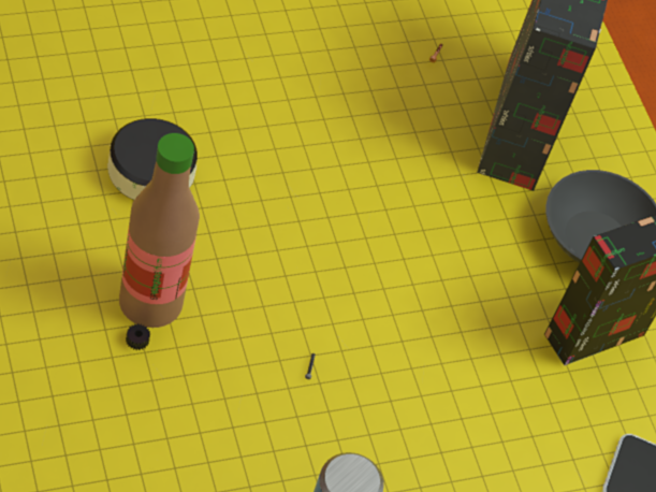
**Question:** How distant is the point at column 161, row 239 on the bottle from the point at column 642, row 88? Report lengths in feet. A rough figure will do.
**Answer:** 6 ft

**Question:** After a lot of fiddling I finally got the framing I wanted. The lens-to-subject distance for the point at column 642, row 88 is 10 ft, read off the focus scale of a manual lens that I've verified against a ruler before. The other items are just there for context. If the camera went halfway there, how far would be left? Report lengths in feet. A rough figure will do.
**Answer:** 5 ft

